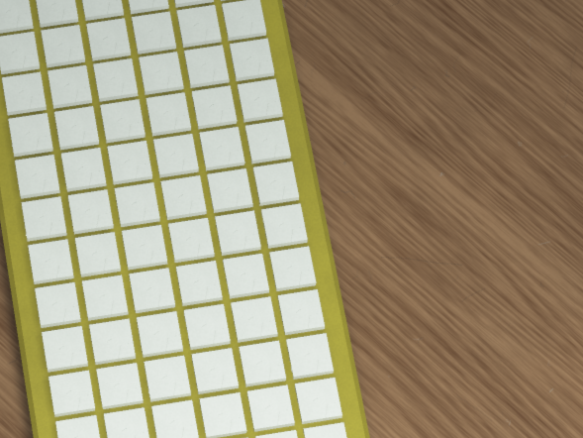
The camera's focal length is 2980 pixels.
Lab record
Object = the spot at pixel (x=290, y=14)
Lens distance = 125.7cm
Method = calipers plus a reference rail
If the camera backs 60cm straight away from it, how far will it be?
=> That would be 185.7cm.
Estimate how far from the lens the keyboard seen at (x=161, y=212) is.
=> The range from the camera to the keyboard seen at (x=161, y=212) is 120.3cm.
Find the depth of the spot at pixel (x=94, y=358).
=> Along the camera's viewing axis, the spot at pixel (x=94, y=358) is 117.6cm out.
